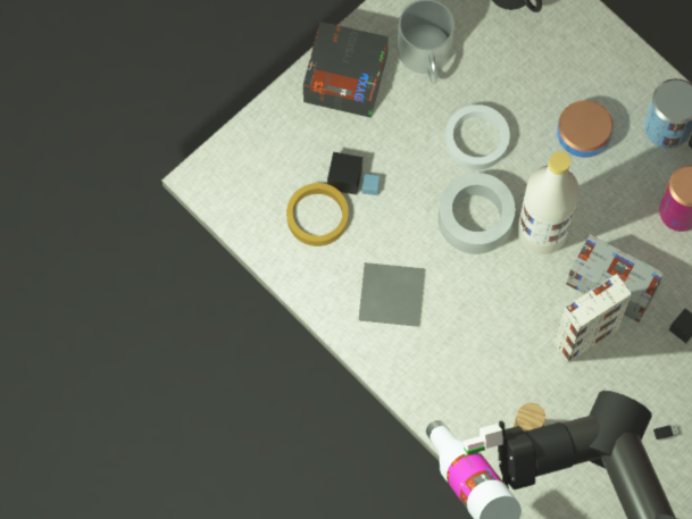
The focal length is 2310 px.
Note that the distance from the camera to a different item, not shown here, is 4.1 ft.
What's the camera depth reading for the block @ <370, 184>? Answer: I'd estimate 11.6 ft.
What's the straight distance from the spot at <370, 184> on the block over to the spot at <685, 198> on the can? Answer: 1.6 ft or so.
